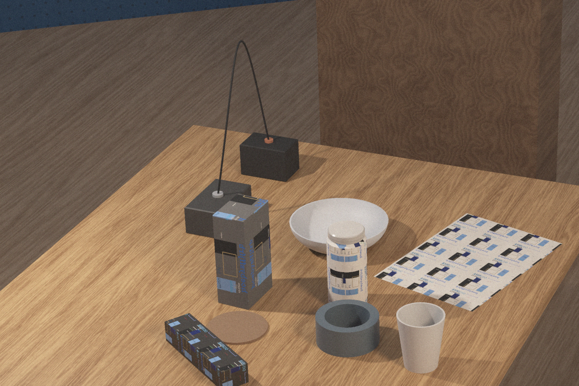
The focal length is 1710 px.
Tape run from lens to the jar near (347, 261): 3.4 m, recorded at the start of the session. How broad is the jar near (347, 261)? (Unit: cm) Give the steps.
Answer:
Depth = 340.0 cm (from the question)
Opposite edges: (327, 262), (366, 261)
Size in pixels = sqrt((366 - 327)**2 + (262 - 261)**2) = 39 px
Real size = depth * size in pixels / focal length = 340.0 * 39 / 1710 = 7.8 cm
